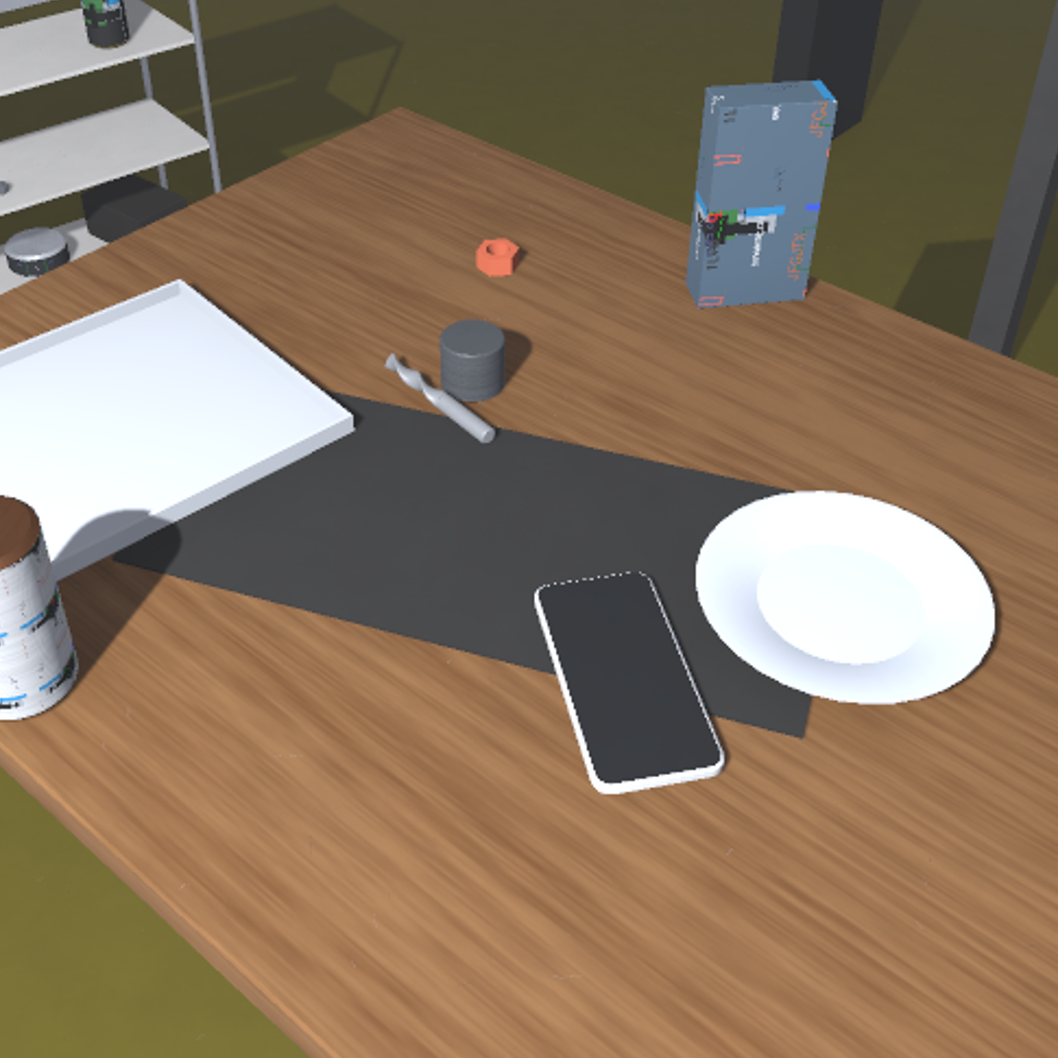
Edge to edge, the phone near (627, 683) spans 76 millimeters.
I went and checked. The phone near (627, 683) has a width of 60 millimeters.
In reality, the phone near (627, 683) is 60 millimeters wide.
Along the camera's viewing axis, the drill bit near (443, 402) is 796 millimeters out.
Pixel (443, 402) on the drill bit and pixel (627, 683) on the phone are 227 millimeters apart.
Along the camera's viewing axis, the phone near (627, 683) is 635 millimeters out.
